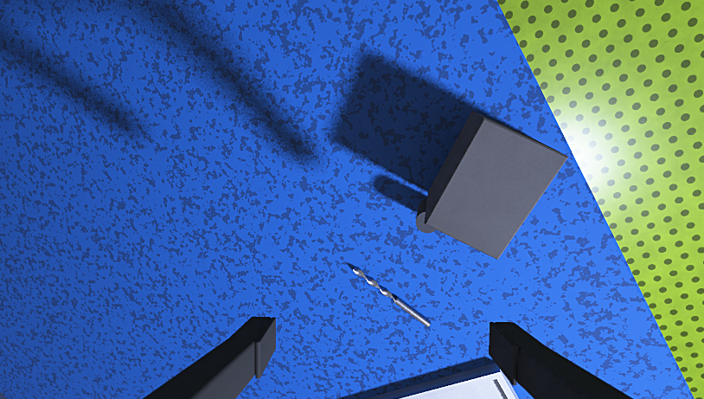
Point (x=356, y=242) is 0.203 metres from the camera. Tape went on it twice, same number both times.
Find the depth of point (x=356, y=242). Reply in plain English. The stated value is 0.203 metres.
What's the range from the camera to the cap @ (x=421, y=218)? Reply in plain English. That's 0.165 metres.
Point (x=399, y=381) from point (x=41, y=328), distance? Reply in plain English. I get 0.312 metres.
